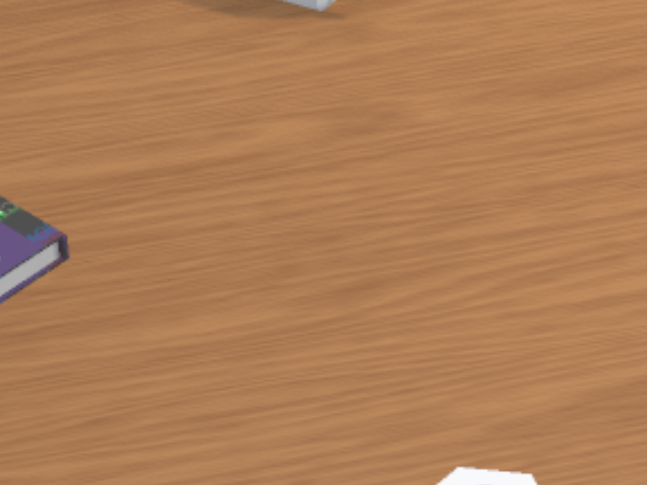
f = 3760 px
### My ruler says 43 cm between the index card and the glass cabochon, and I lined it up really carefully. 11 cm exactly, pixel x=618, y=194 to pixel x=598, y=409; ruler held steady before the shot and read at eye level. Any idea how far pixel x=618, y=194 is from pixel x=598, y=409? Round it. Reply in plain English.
According to the information above, 11 cm.

